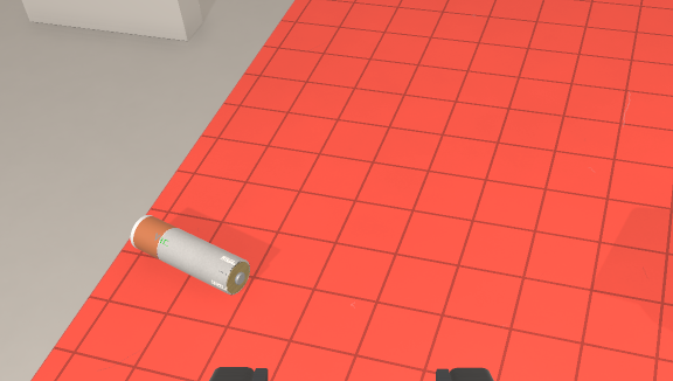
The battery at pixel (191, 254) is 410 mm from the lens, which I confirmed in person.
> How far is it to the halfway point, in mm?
That comes to 205 mm.
